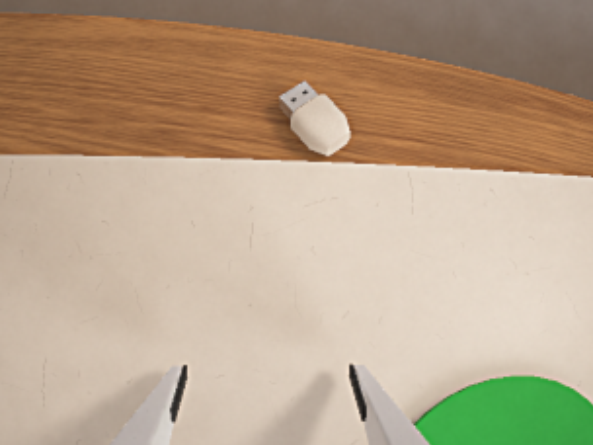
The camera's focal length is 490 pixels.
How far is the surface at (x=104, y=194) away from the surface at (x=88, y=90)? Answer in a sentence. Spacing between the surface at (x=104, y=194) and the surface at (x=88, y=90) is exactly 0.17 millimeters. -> It looks closer to 48 millimeters, so I'd double-check that 0.17 millimeters.
